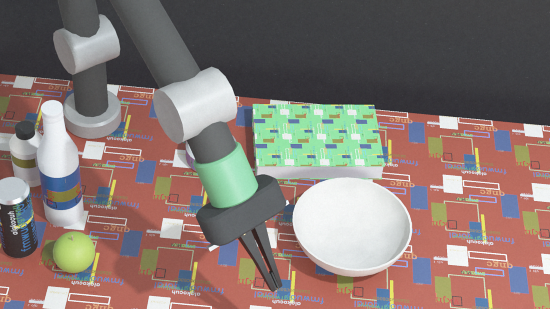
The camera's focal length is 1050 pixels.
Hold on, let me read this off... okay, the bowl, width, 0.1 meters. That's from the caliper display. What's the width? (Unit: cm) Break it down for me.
Real size ≈ 10.0 cm (as stated)
There's nothing to calculate: the width is 10.0 cm.
